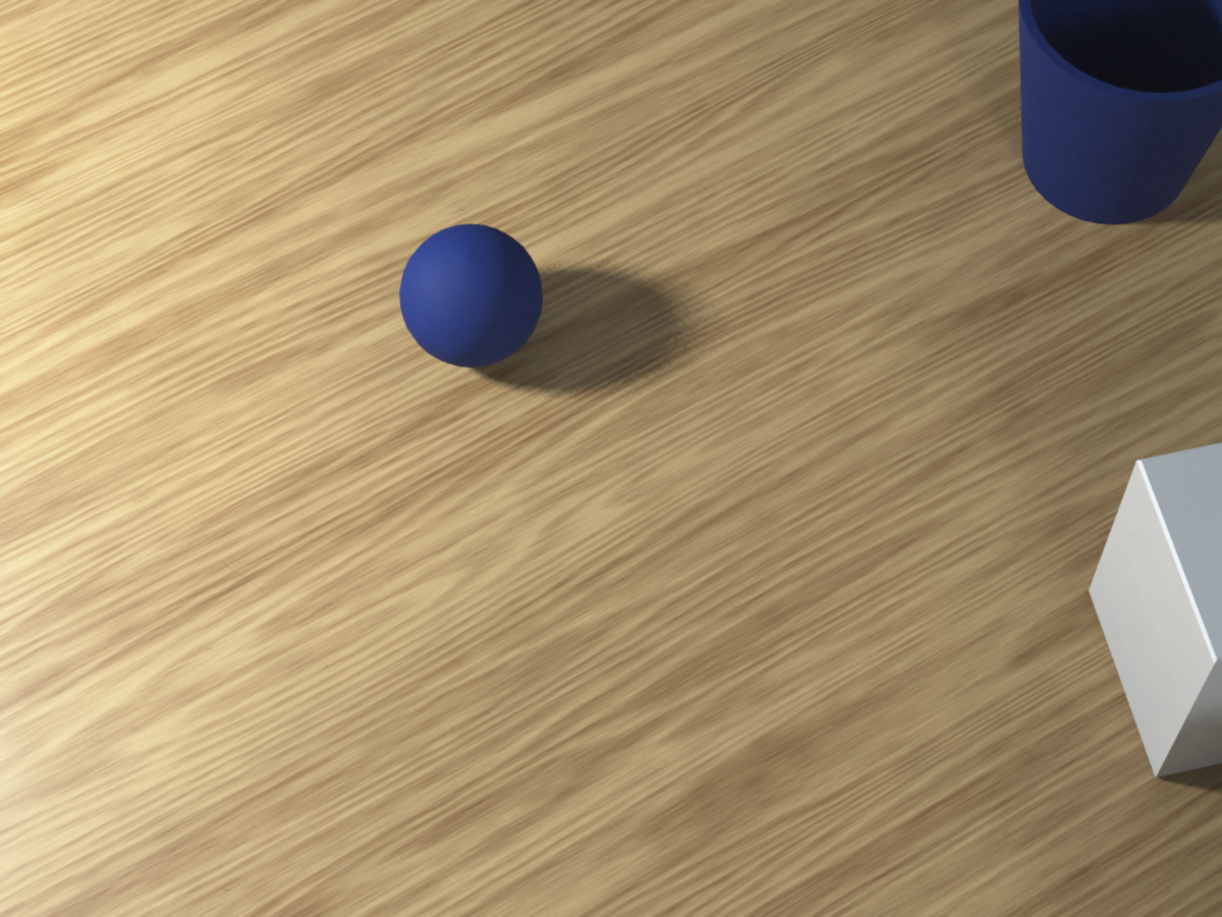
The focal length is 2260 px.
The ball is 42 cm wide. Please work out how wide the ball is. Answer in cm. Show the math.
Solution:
42 cm can't be right, so I'll go by the picture.
Distance from the camera ~ 66.3 cm
Opposite edges: (408, 264), (535, 328)
Apparent size = sqrt((535 - 408)**2 + (328 - 264)**2) = 142 px
Real size = distance from the camera * apparent size / focal length = 66.3 * 142 / 2260 = 4.2 cm
